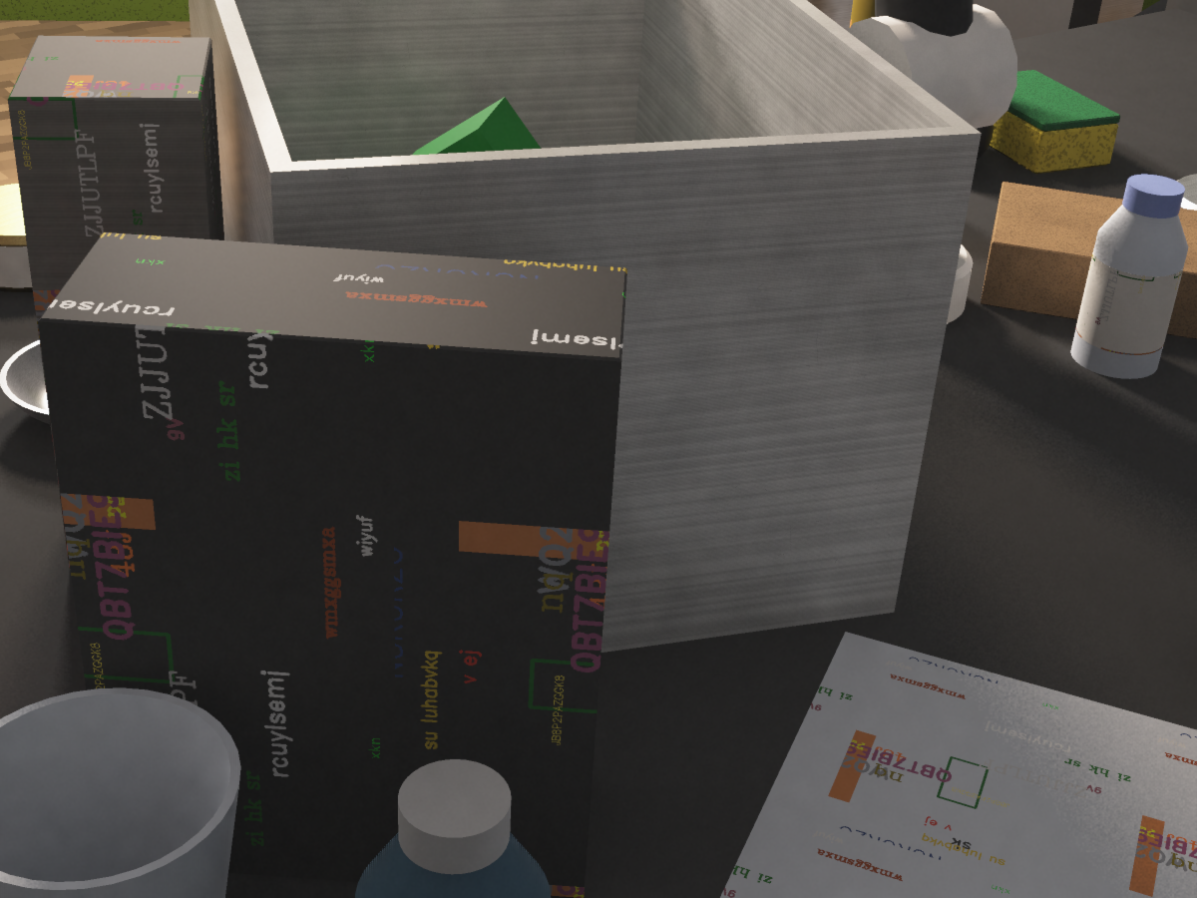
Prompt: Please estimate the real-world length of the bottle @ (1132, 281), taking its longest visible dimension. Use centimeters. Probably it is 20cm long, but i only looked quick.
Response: about 11.2cm

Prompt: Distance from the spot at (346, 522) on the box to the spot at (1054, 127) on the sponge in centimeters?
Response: about 82.4cm

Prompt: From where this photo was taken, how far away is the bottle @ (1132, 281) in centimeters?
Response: about 90.4cm

